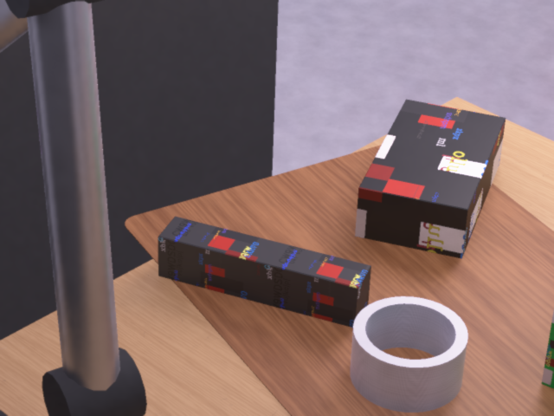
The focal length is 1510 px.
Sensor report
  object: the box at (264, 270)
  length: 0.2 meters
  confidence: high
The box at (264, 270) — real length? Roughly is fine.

0.2 meters

